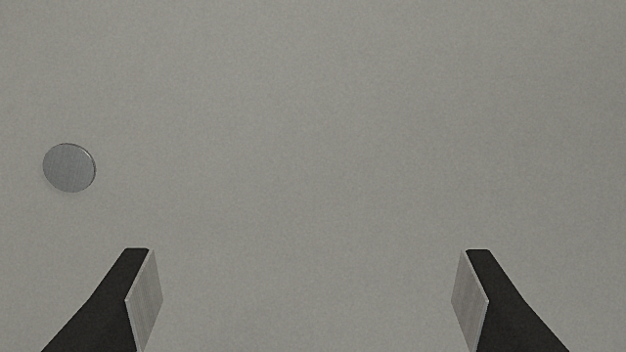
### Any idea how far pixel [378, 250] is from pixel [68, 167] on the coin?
About 134 millimetres apart.

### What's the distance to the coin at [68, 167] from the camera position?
That's 186 millimetres.

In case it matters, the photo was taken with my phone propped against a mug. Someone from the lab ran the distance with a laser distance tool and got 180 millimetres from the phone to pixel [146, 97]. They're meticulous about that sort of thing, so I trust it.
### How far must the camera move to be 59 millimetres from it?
That would be 121 millimetres.

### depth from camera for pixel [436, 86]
Depth: 185 millimetres.

